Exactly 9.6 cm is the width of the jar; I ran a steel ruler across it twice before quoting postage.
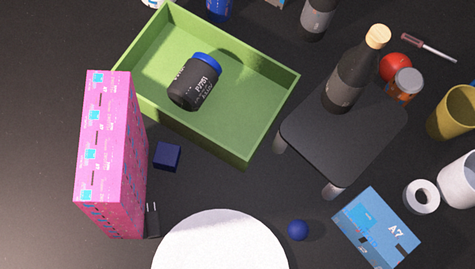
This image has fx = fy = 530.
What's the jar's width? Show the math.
True span: about 9.6 cm, as given
No estimate is needed, so the answer is 9.6 cm.
